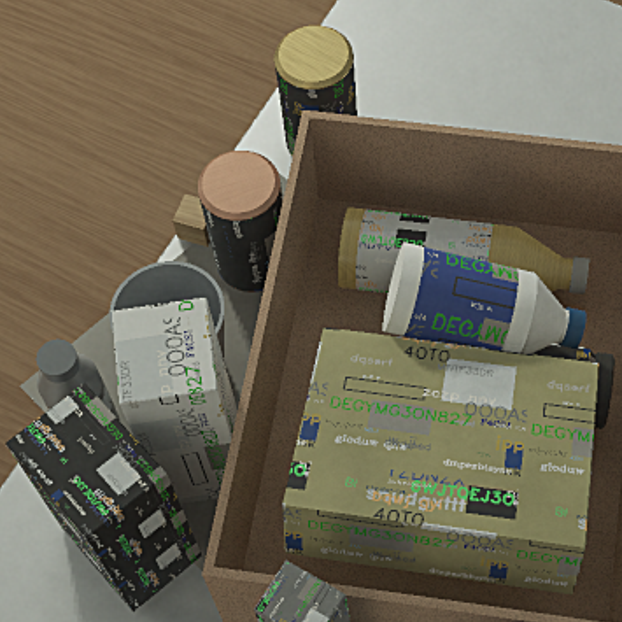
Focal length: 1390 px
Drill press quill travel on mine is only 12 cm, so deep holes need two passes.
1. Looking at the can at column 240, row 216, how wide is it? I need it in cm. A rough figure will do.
6 cm.
